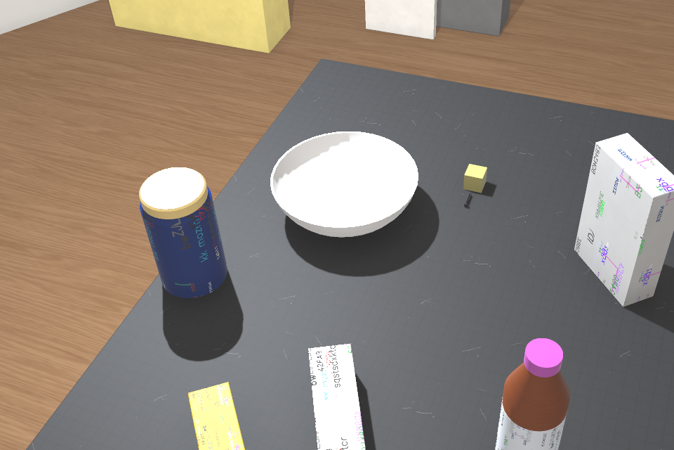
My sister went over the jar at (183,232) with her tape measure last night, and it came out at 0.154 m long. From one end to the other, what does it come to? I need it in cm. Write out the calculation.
Actual size ≈ 15.4 cm (given)
There's nothing to calculate: the length is 15.4 cm.
